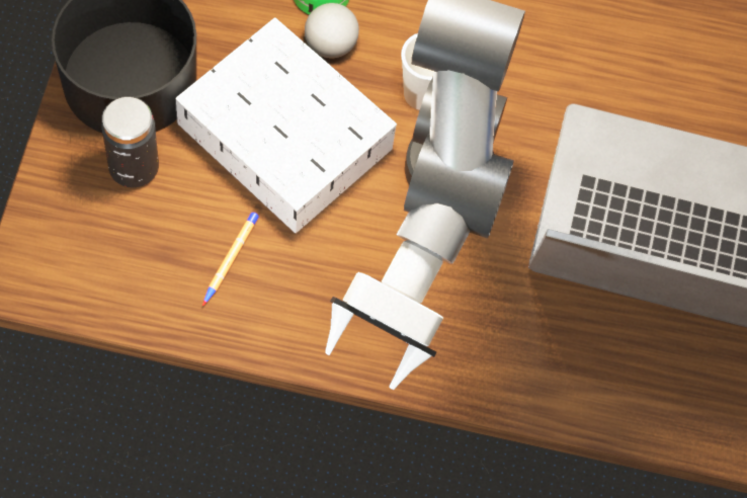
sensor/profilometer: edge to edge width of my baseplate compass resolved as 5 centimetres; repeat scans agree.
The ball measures 6 centimetres across.
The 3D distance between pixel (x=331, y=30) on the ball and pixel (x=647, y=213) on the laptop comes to 43 centimetres.
